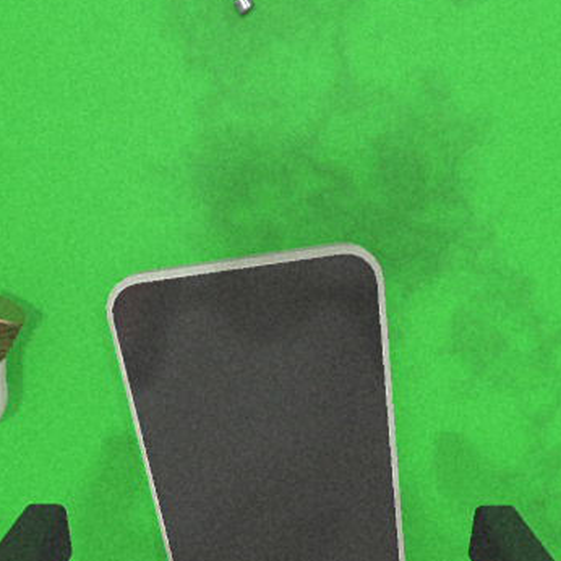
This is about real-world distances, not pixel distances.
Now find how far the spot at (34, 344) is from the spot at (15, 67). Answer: 7.4 centimetres.
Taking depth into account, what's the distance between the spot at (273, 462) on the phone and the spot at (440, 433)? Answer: 5.3 centimetres.
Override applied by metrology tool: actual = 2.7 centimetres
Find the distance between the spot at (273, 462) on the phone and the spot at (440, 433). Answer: 2.7 centimetres.
